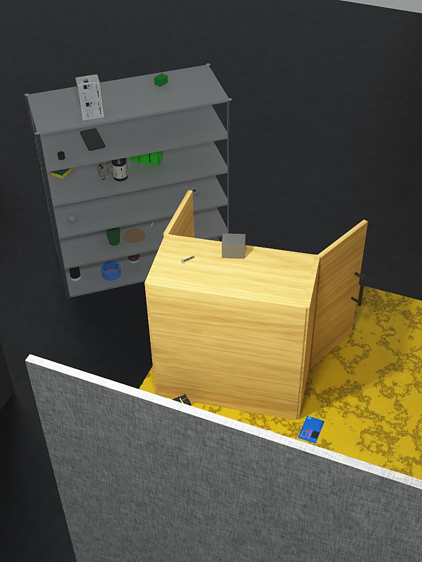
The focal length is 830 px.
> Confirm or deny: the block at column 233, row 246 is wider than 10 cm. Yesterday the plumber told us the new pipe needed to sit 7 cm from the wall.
No
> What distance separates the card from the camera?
242 cm
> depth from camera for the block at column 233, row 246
224 cm
